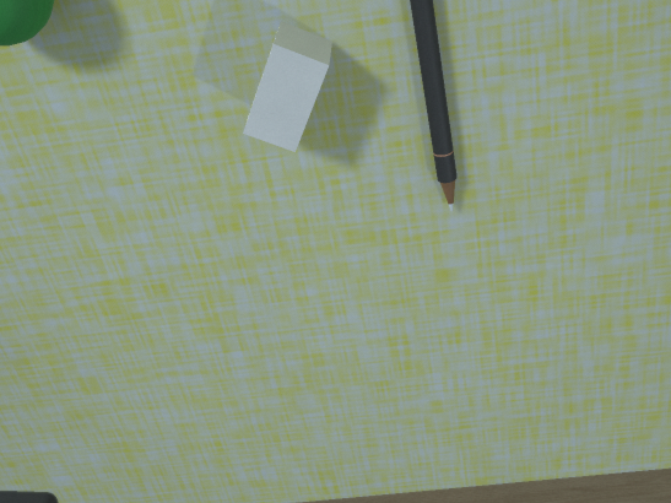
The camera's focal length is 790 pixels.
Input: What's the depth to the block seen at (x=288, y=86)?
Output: ~323 mm.
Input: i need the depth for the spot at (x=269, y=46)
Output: ~344 mm.
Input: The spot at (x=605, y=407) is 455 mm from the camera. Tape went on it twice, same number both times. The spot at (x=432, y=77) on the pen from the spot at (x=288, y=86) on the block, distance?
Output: ~63 mm.
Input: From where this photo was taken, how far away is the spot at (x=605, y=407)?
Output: 455 mm.
